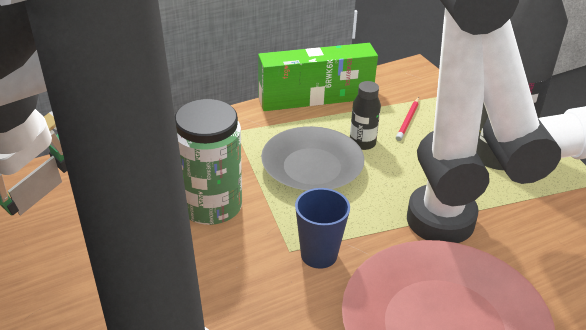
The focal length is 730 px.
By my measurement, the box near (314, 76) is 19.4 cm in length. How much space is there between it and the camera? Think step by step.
Real size ≈ 19.4 cm (your figure)
Edge pixels: (258, 82), (376, 71)
Apparent size = √((376 − 258)² + (82 − 71)²) = 119 px
Depth = focal length × real size ÷ apparent size = 730 × 19.4 ÷ 119 = 119.0 cm
